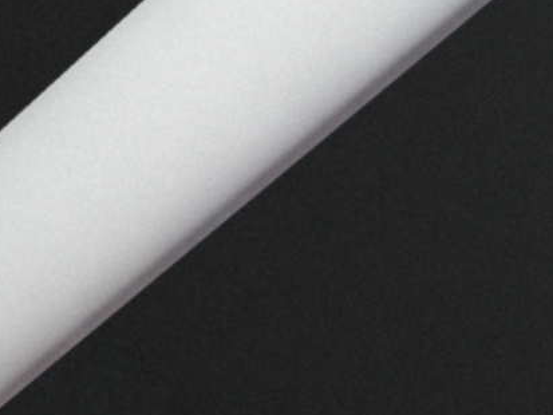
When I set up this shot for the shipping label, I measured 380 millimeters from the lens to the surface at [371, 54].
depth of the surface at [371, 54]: 380 millimeters.
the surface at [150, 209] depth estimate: 393 millimeters.
